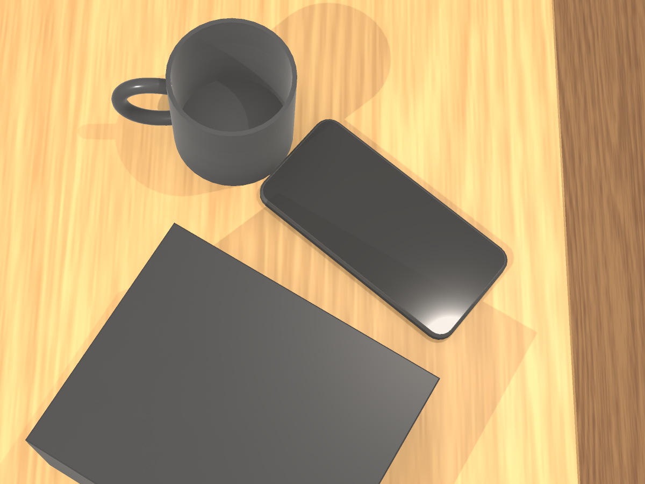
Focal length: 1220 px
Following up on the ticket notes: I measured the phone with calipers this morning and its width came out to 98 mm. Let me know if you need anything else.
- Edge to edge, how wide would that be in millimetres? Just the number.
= 98
